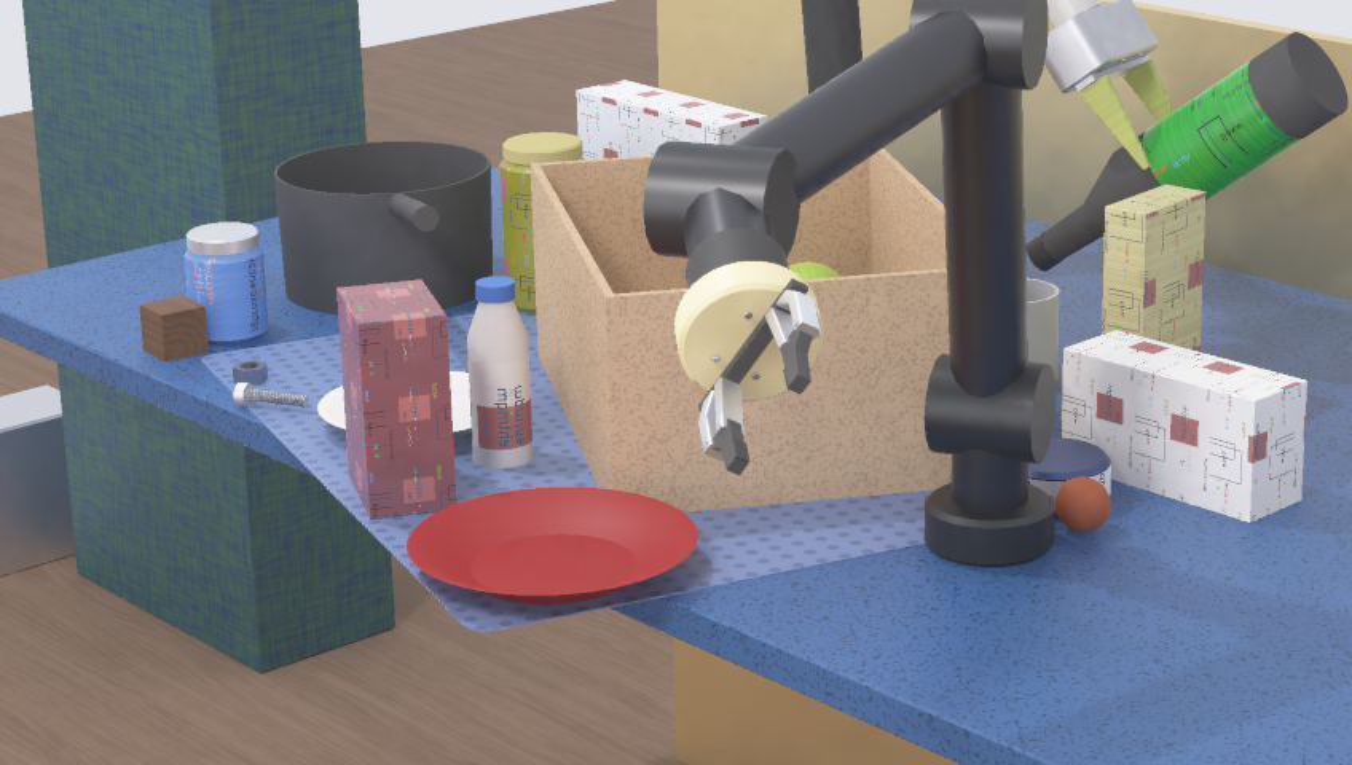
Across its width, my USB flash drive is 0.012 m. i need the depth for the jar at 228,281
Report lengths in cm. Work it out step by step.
True size ≈ 6.7 cm
Opposite edges: (186, 286), (263, 281)
Apparent size = √((263 − 186)² + (286 − 281)²) = 77 px
Focal length ≈ 2890 px
Distance from the camera = focal length × true size ÷ apparent size = 2890 × 6.7 ÷ 77 = 251.5 cm
